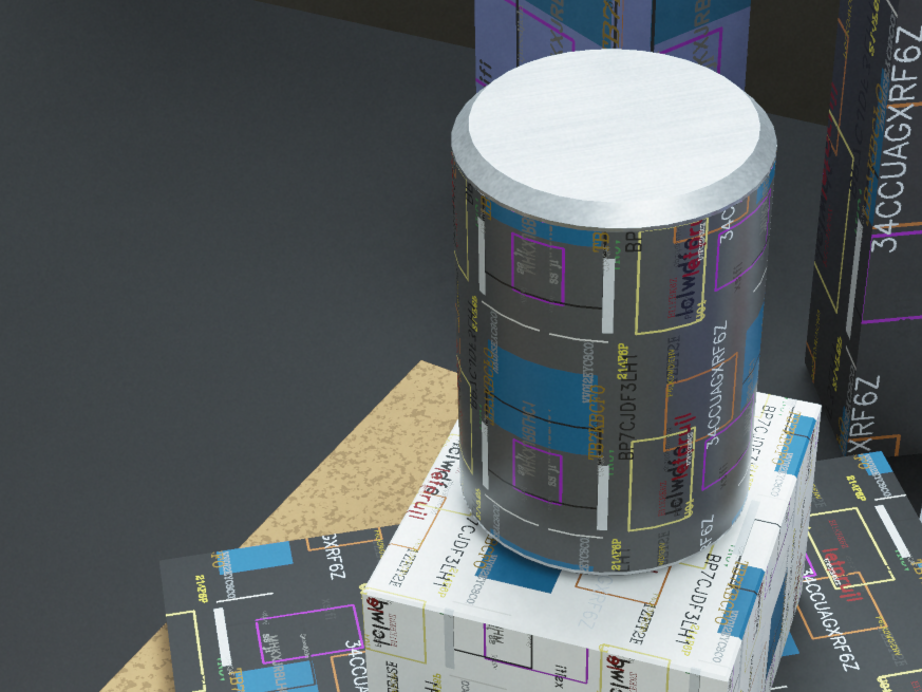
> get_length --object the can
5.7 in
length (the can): 5.7 in
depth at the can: 20.8 in
